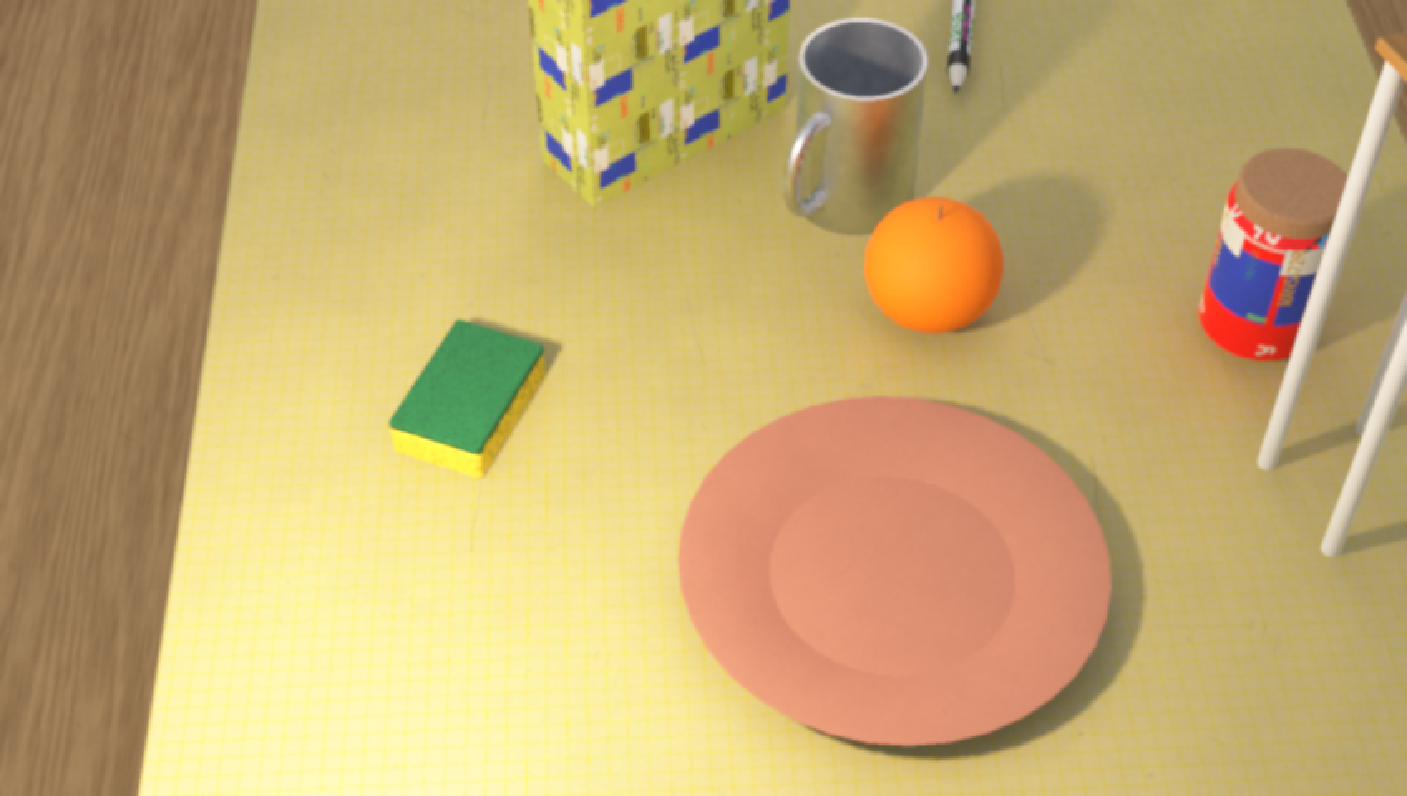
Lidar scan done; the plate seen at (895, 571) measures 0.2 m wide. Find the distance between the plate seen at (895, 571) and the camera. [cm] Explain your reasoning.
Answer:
Real size = 20.0 cm (your figure)
Edges: (680, 551), (1111, 590)
Size in pixels = sqrt((1111 - 680)^2 + (590 - 551)^2) = 433 px
Focal length: about 2010 px
Distance = focal length * real size / size in pixels = 2010 * 20.0 / 433 = 92.8 cm
